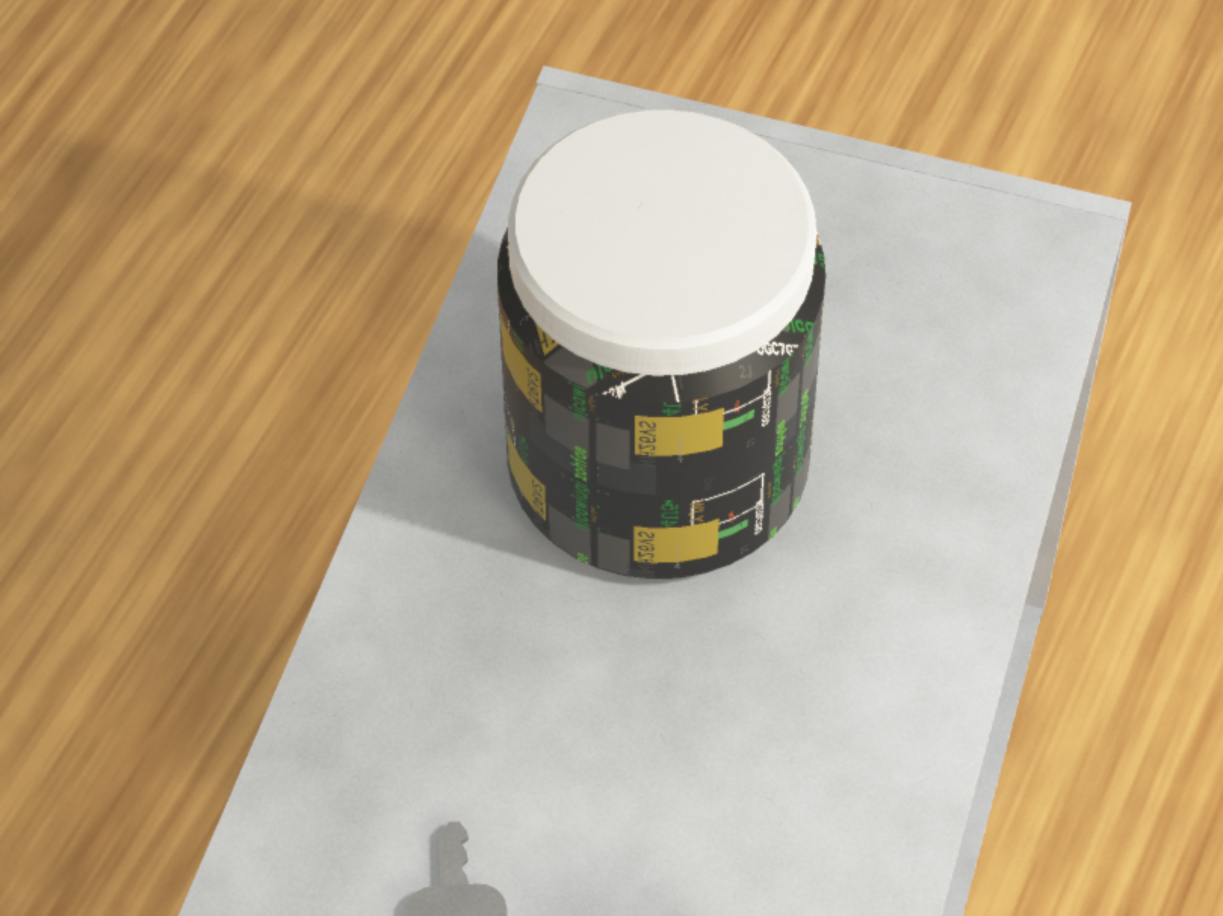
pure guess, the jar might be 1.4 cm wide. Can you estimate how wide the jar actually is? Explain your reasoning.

Depth ≈ 78.2 cm
Endpoints: (501, 343), (820, 343)
Span in pixels = 820 − 501 = 319 px
Focal length ≈ 2990 px
Real span = depth × span in pixels ÷ focal length = 78.2 × 319 ÷ 2990 = 8.3 cm
